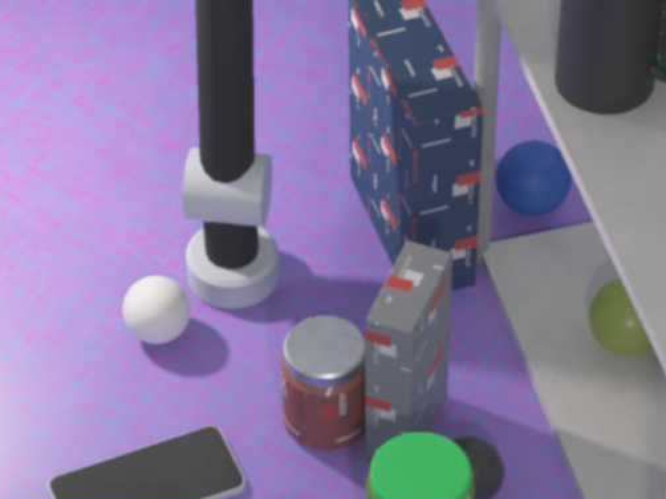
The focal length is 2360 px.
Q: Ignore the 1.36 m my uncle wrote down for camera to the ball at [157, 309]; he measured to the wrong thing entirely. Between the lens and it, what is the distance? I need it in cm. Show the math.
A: Real size ≈ 5.4 cm
Endpoints: (124, 309), (189, 309)
Size in the image = 189 - 124 = 65 px
Depth = focal length · real size / size in the image = 2360 · 5.4 / 65 = 196.1 cm
